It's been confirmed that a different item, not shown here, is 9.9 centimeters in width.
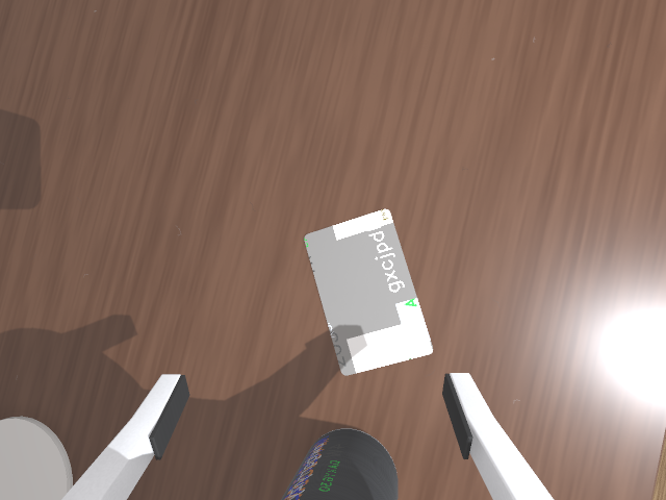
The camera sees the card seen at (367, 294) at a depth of 21.8 centimeters.
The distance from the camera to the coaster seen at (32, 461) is 24.6 centimeters.
